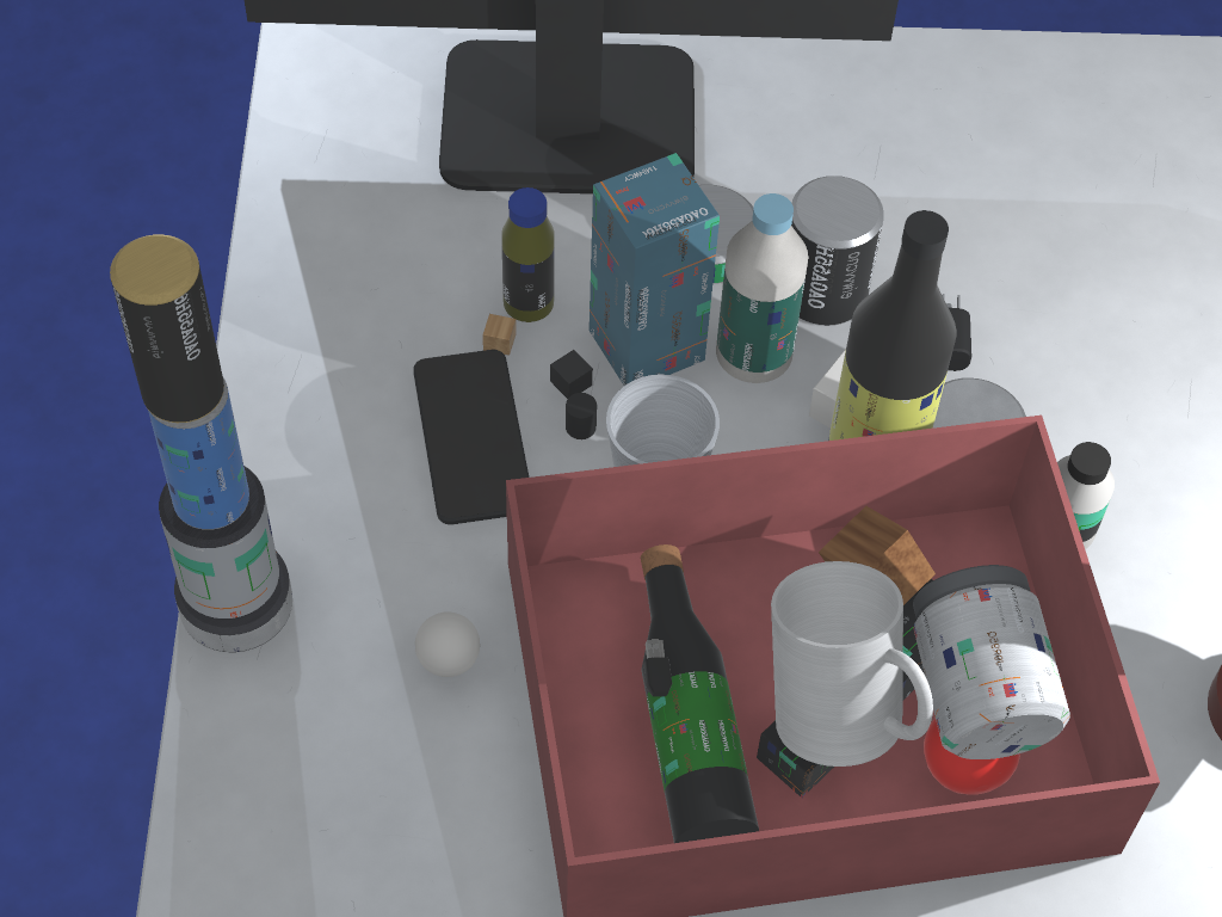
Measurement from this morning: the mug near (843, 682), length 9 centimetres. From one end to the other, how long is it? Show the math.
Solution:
Physical span ≈ 9.0 cm (your figure)
So the length is 9.0 cm.
